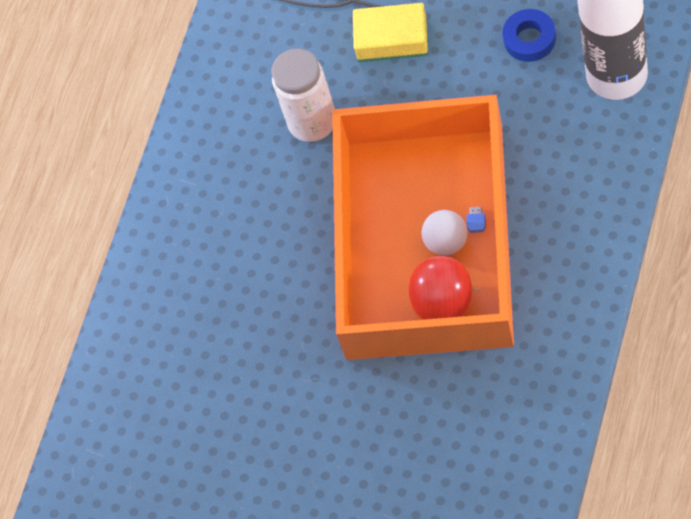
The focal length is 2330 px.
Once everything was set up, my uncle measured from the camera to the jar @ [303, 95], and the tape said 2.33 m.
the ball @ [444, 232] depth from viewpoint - 2.29 m
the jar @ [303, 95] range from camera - 2.33 m
